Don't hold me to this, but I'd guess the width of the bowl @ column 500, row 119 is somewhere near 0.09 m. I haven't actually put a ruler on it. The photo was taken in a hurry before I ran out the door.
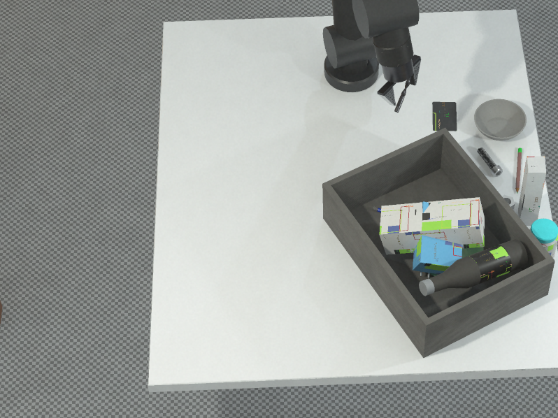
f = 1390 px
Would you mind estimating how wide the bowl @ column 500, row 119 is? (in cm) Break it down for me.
Depth ≈ 309.2 cm
Edge pixels: (474, 119), (526, 119)
Size in pixels = 526 − 474 = 52 px
Actual size = depth × size in pixels / focal length = 309.2 × 52 / 1390 = 11.6 cm
